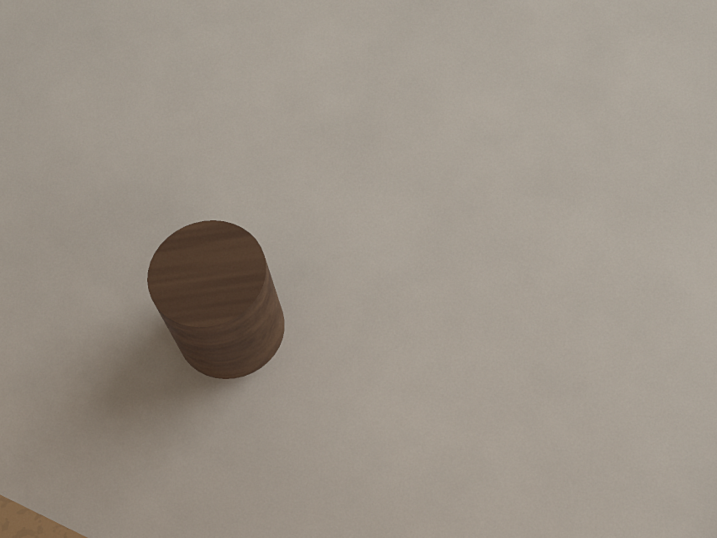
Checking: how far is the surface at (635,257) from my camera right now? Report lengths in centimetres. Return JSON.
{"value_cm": 40}
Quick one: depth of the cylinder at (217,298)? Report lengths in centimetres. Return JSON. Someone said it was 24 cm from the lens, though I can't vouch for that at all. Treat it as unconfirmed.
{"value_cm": 36}
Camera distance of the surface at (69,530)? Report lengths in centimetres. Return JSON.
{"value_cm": 19}
